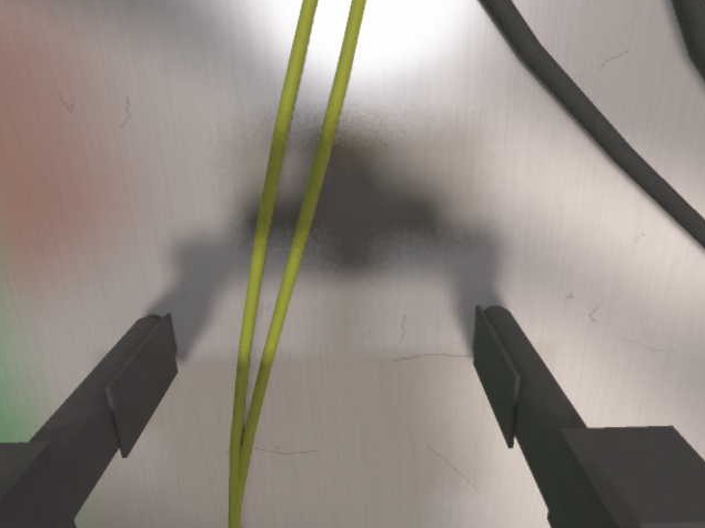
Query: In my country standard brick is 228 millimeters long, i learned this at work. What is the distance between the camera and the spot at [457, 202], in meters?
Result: 0.117 m
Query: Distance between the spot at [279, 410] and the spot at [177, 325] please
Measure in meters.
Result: 0.037 m
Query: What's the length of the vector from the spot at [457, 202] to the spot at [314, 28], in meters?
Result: 0.05 m
